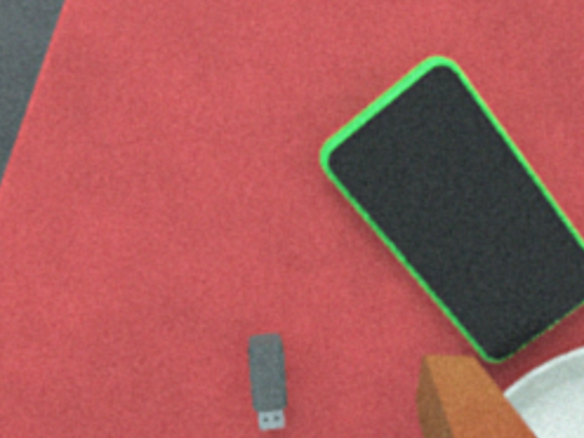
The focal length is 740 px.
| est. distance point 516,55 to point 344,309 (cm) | 13.5 |
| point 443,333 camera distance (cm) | 36.2 |
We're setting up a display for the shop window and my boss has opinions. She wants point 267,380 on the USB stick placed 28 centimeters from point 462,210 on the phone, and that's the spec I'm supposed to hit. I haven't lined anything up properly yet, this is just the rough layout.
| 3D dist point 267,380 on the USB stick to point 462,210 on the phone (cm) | 11.8 |
